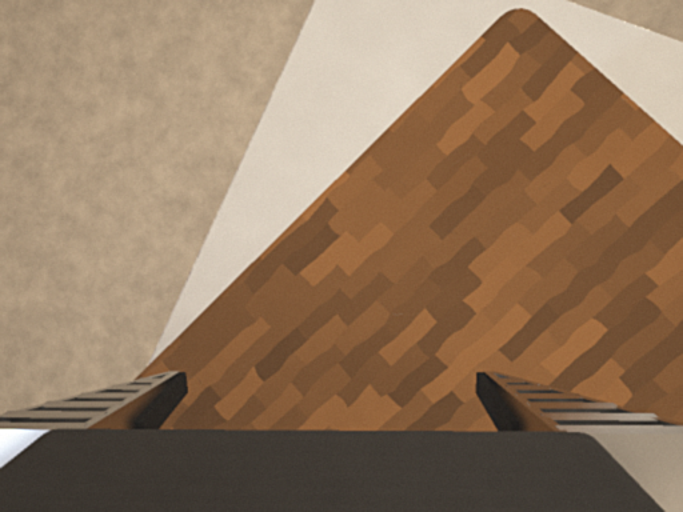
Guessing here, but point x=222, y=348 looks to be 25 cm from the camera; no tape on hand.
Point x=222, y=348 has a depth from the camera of 22 cm.
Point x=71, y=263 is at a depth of 107 cm.
